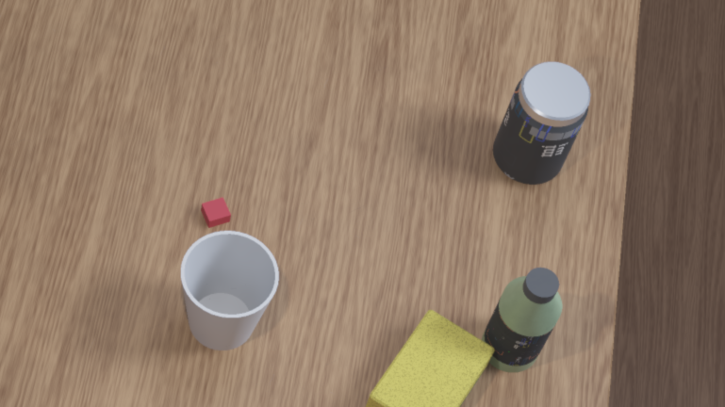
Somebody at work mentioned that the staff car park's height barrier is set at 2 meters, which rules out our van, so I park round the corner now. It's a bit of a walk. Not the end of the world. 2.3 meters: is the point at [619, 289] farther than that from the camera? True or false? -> True.
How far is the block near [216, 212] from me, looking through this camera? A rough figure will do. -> 1.7 meters.
